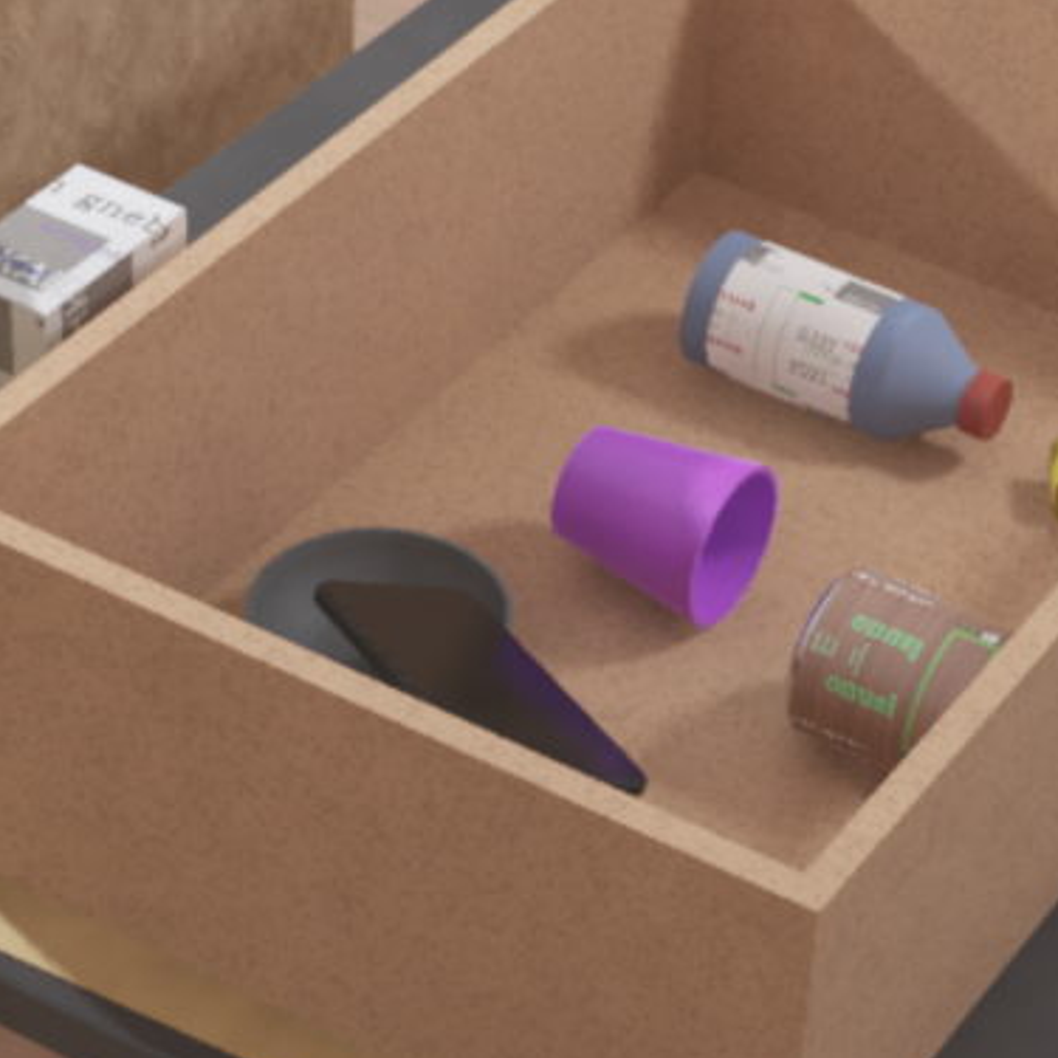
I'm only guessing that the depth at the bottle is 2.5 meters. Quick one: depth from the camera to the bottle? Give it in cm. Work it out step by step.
Actual span ≈ 6.1 cm
Edge pixels: (823, 412), (873, 287)
Apparent span = √((873 - 823)² + (412 - 287)²) = 135 px
Focal length ≈ 4190 px
Distance = focal length × actual span / apparent span = 4190 × 6.1 / 135 = 189.3 cm
